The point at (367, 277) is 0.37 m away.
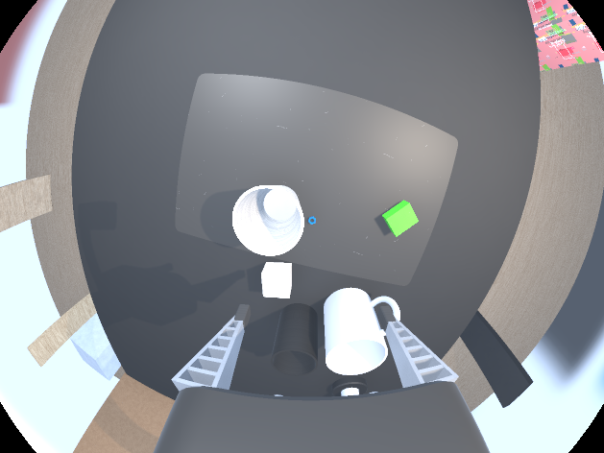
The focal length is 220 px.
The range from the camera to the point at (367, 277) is 0.37 m.
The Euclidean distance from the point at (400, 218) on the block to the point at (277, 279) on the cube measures 0.21 m.
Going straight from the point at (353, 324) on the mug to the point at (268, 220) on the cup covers 0.2 m.
